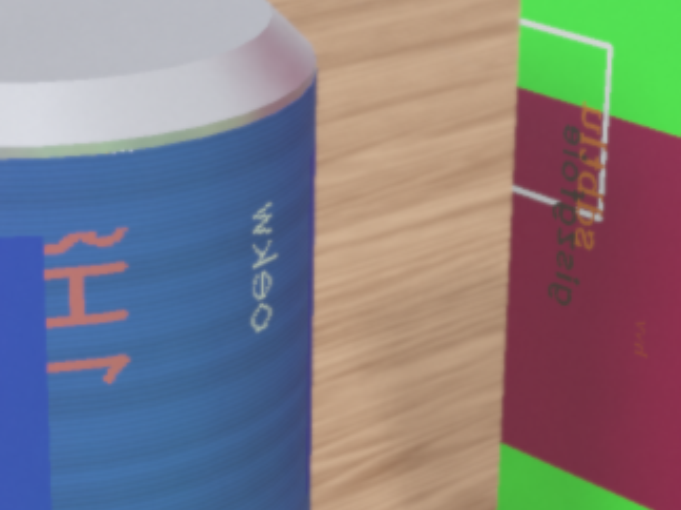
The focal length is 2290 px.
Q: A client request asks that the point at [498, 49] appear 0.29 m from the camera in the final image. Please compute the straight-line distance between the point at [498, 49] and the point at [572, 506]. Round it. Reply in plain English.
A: About 0.41 m.
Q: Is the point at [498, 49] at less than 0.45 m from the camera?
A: nope
